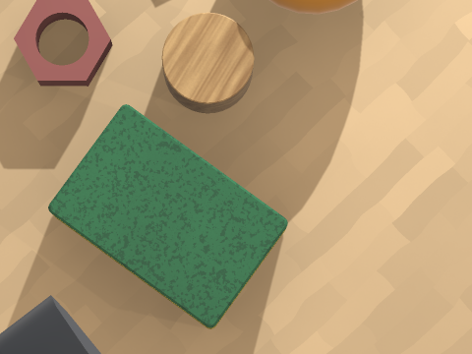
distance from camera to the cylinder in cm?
104.5 centimeters.
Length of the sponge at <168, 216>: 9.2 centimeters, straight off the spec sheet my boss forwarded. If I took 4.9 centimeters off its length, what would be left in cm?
4.3 centimeters.
